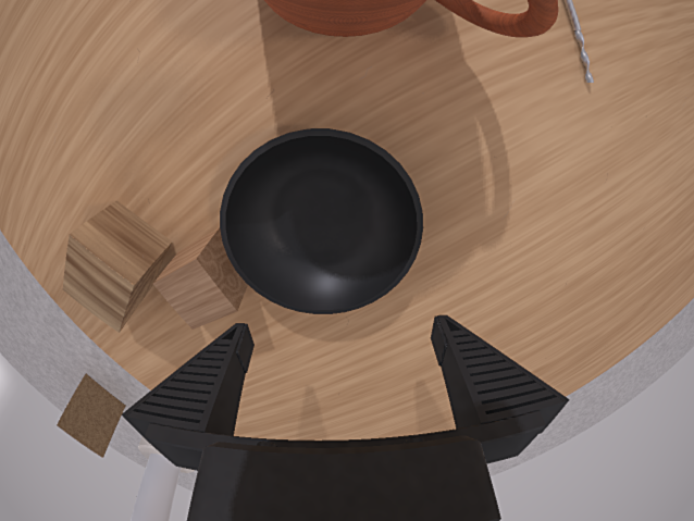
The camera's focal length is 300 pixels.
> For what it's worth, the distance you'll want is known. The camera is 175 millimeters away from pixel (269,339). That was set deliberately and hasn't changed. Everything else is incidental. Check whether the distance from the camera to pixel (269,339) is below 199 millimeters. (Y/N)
Y
